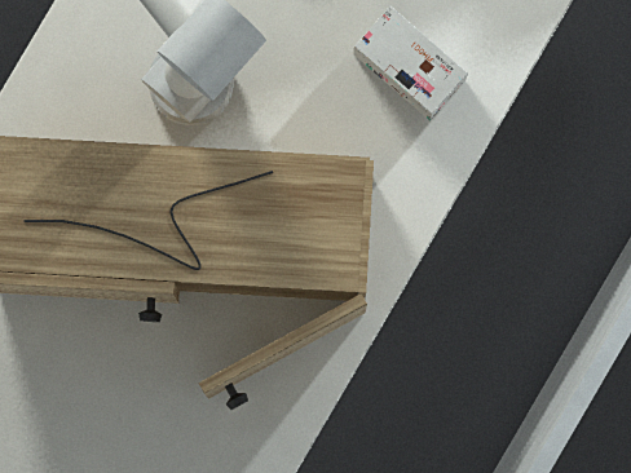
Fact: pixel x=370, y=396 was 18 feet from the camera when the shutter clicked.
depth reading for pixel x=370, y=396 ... 18 feet.
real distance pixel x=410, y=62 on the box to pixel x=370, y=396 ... 3 feet.
